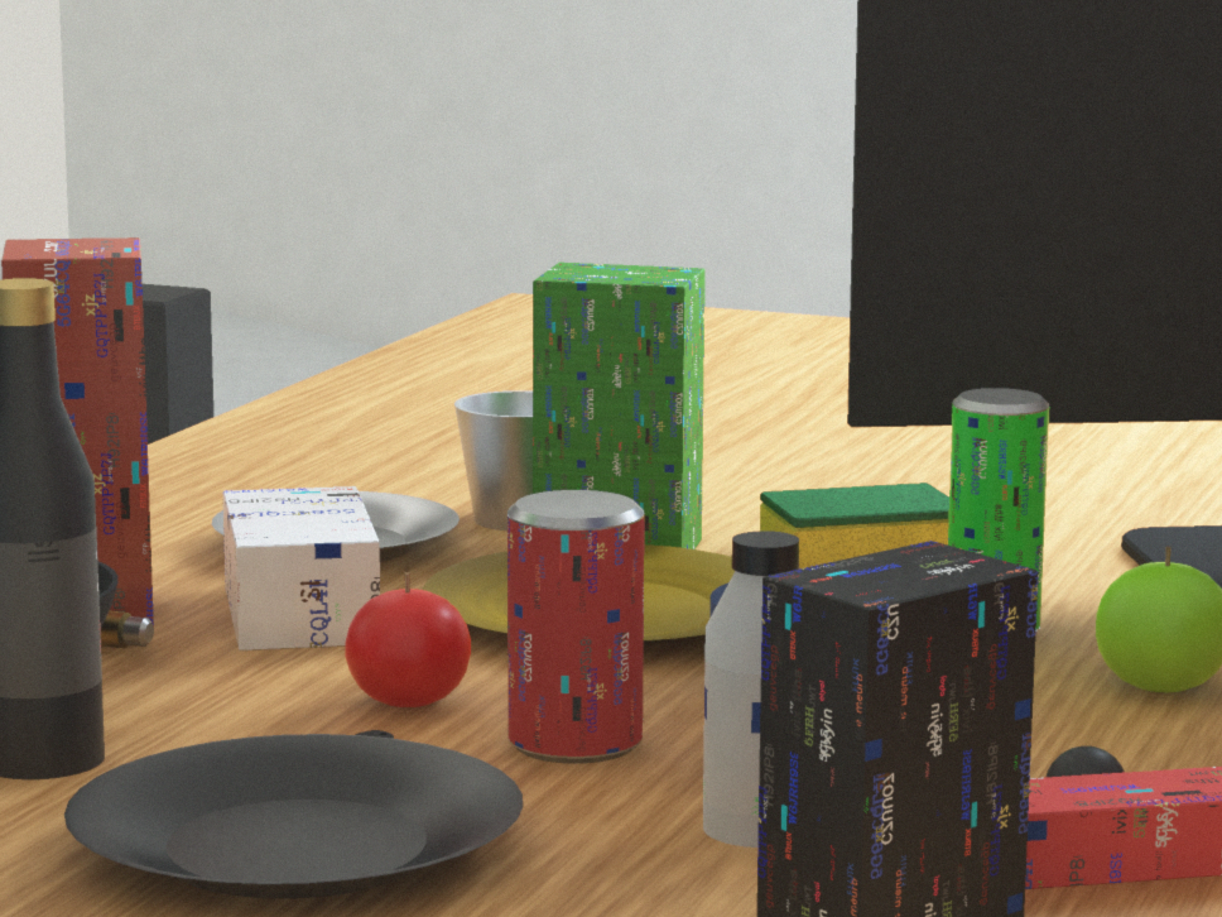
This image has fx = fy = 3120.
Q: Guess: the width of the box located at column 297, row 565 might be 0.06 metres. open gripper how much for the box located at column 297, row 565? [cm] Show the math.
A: Depth ≈ 169.2 cm
Edges: (224, 571), (378, 565)
Size in pixels = √((378 - 224)² + (571 - 565)²) = 154 px
Real size = depth × size in pixels / focal length = 169.2 × 154 / 3120 = 8.4 cm
